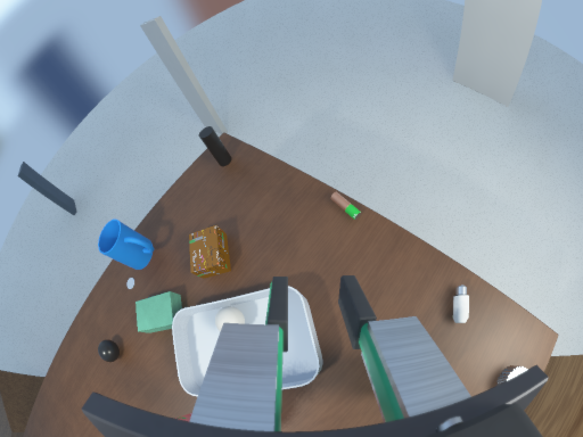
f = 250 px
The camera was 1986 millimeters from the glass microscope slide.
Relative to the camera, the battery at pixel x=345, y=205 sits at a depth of 349 millimeters.
